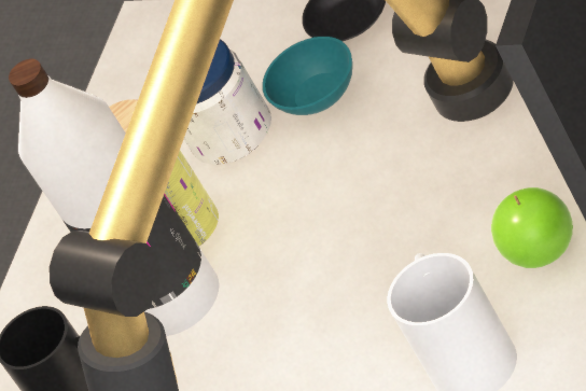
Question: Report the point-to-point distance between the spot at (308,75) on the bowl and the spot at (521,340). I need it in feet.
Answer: roughly 1.4 ft

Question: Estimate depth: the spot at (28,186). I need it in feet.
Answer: roughly 14.9 ft

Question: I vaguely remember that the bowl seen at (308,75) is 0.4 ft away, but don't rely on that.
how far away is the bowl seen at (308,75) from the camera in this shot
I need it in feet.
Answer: roughly 10.3 ft

